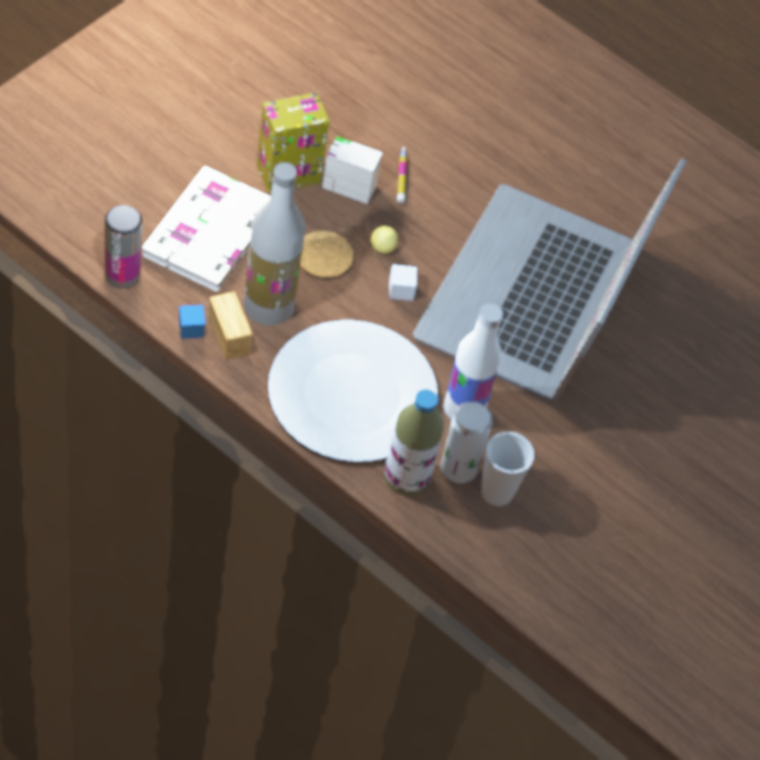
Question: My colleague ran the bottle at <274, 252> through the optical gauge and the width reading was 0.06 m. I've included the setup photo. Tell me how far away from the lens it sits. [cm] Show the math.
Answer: Real size = 6.0 cm (your figure)
Endpoints: (251, 240), (301, 247)
Size in the image = √((301 - 251)² + (247 - 240)²) = 50 px
Focal length ≈ 1970 px
Depth = focal length · real size / size in the image = 1970 · 6.0 / 50 = 236.4 cm
